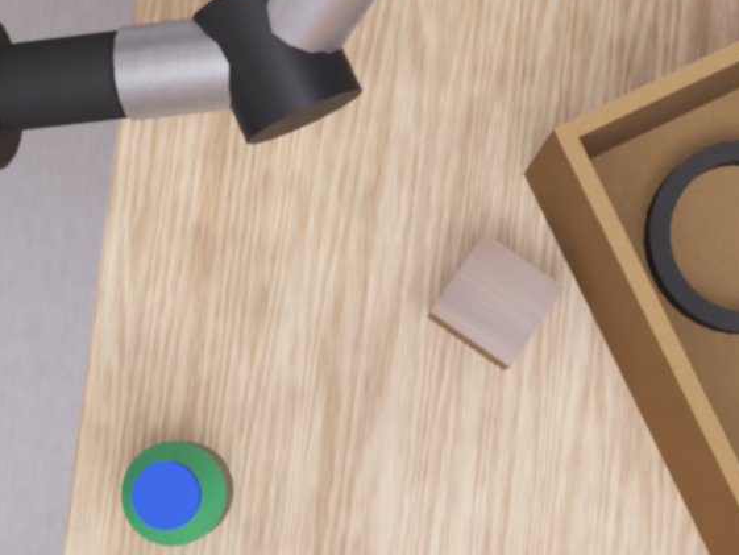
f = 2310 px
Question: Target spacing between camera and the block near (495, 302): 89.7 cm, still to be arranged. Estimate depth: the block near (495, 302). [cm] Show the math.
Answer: Physical size: about 4.7 cm
Opposite edges: (456, 275), (535, 330)
Size in the image = sqrt((535 - 456)^2 + (330 - 275)^2) = 96 px
Depth = focal length * physical size / size in the image = 2310 * 4.7 / 96 = 113.1 cm
